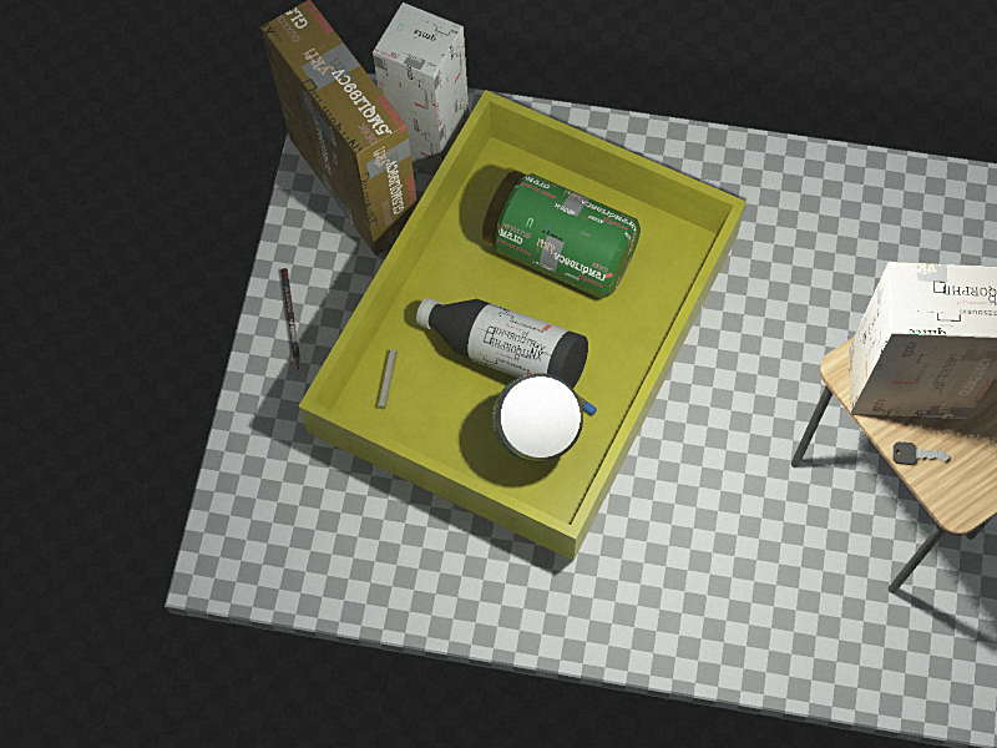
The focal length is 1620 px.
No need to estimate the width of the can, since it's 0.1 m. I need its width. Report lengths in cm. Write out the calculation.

Actual span ≈ 10.0 cm (as stated)
Answer: 10.0 cm
